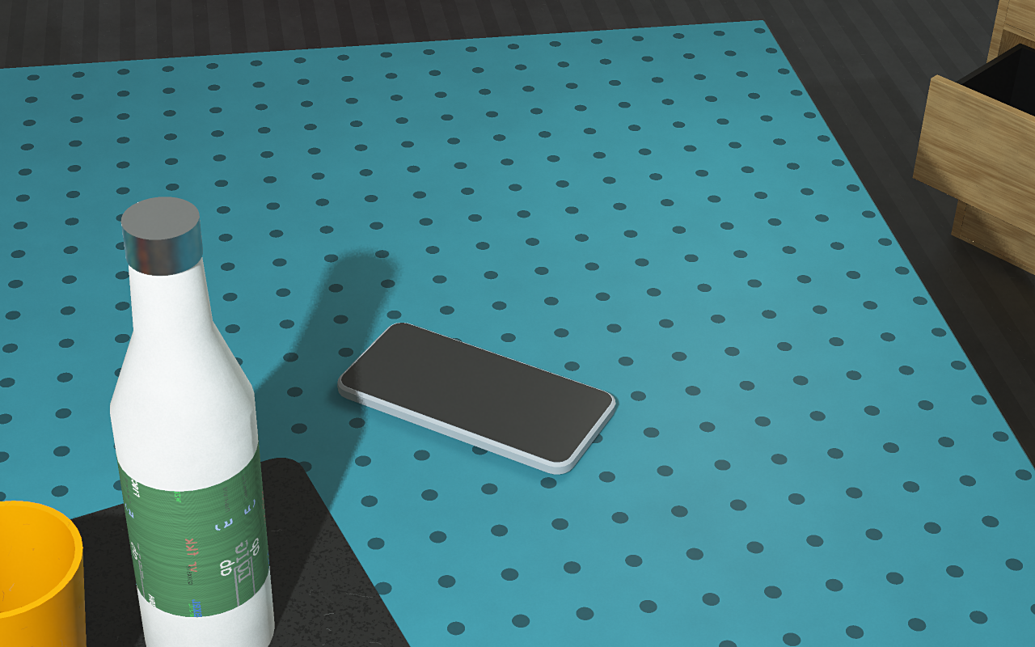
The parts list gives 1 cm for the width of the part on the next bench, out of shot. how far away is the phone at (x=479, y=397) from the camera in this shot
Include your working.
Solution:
Actual size ≈ 14.3 cm
Edge pixels: (359, 356), (595, 438)
Size in the image = √((595 - 359)² + (438 - 356)²) = 250 px
Focal length ≈ 1770 px
Depth = focal length · actual size / size in the image = 1770 · 14.3 / 250 = 101.2 cm
